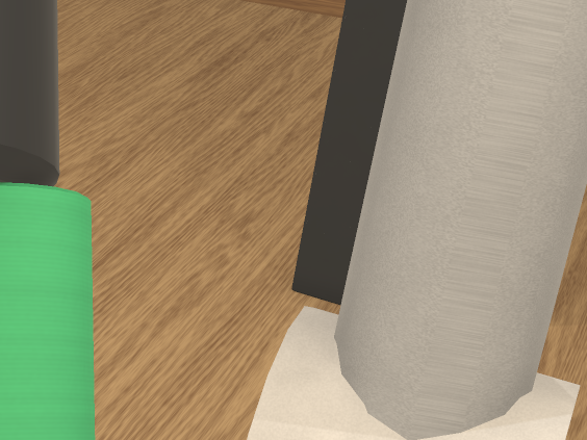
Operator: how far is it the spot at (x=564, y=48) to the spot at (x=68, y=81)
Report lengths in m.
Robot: 2.893
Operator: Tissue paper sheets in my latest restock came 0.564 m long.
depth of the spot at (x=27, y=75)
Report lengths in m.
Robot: 0.179
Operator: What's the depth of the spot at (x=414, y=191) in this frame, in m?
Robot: 0.481
